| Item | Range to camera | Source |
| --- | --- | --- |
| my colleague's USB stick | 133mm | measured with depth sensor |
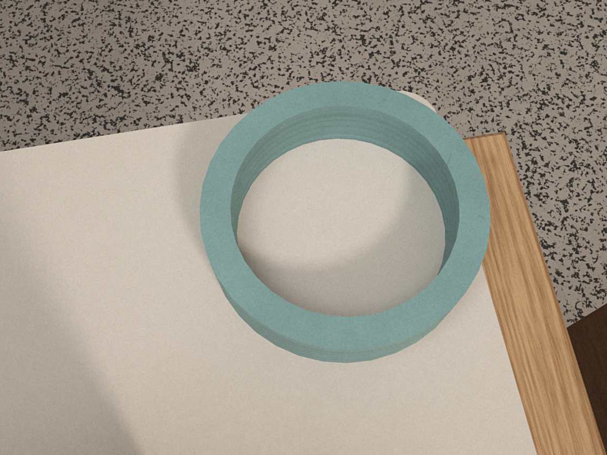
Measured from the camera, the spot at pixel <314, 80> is 1340mm away.
